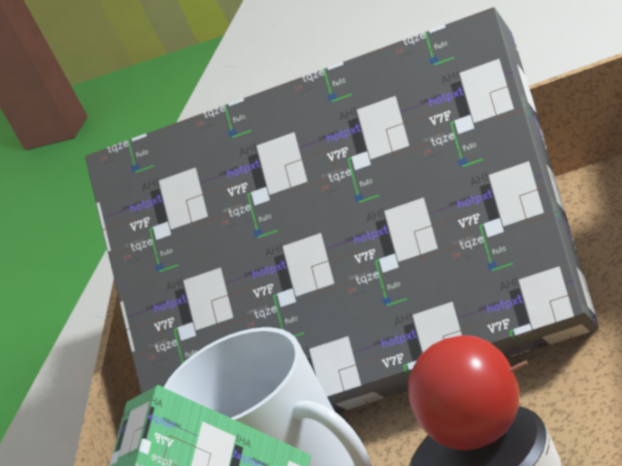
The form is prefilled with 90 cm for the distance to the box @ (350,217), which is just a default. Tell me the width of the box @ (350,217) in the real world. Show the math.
Depth ≈ 124.8 cm
Edges: (120, 305), (551, 166)
Size in pixels = √((551 − 120)² + (305 − 166)²) = 453 px
Focal length ≈ 1980 px
Real size = depth × size in pixels / focal length = 124.8 × 453 / 1980 = 28.6 cm
